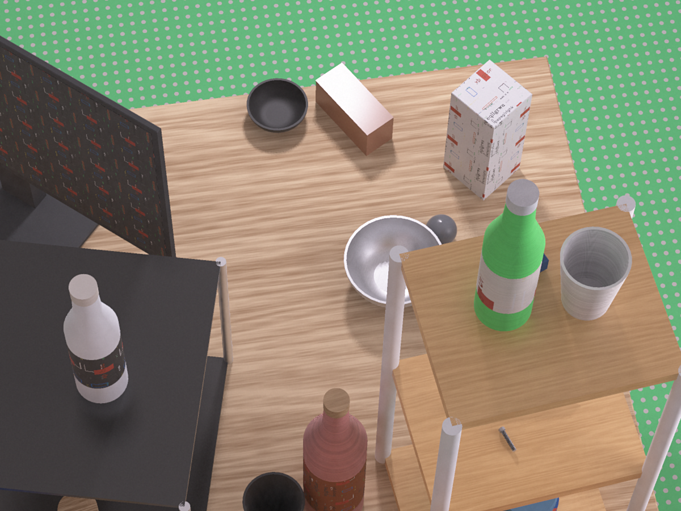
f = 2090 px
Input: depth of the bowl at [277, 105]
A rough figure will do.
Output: 290cm
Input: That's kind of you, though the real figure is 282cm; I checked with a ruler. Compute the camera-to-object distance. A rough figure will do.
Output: 282cm
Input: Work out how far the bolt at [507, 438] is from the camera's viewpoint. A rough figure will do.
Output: 230cm
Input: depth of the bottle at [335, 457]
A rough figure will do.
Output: 237cm
